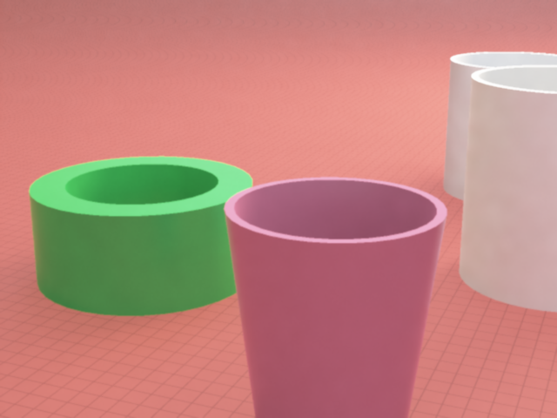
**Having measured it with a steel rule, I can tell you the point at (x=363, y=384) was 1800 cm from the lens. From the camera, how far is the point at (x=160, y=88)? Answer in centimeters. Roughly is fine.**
~100 cm

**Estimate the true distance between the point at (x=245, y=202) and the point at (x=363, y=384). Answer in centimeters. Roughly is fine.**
~7 cm

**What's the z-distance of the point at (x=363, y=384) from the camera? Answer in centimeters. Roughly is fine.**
Roughly 26 cm. The 1800 cm figure must have the wrong number or unit.

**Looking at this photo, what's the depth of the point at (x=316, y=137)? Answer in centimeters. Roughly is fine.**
~76 cm

